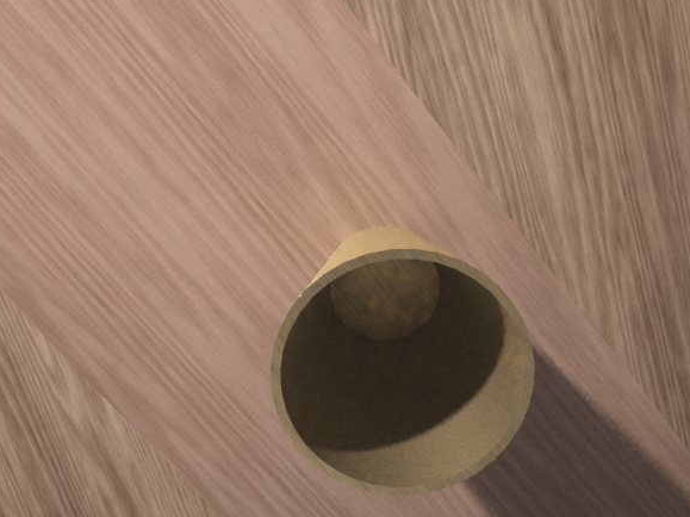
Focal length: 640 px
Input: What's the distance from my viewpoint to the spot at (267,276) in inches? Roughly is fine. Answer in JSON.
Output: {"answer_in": 12}
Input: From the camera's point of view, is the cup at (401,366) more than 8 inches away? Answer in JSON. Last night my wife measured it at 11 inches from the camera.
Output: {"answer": true}
